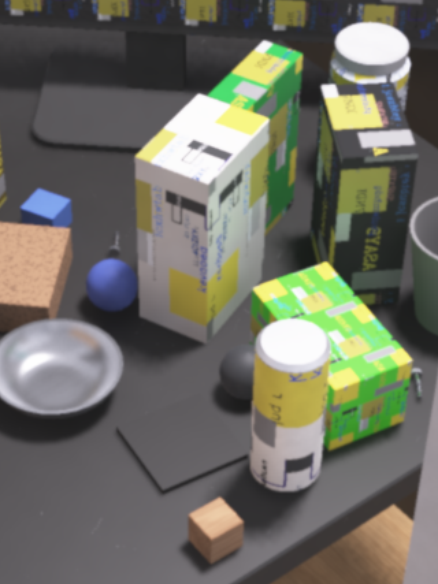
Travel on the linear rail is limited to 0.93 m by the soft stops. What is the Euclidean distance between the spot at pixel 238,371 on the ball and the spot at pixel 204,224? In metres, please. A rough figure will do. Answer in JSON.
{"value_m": 0.12}
